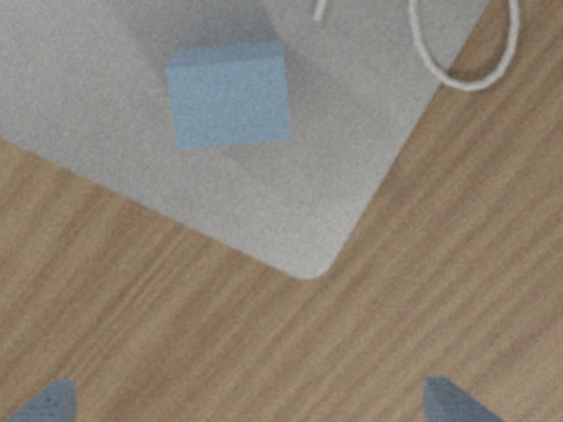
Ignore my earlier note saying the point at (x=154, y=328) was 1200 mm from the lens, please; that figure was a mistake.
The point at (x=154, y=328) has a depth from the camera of 466 mm.
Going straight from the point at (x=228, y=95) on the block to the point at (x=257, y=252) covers 112 mm.
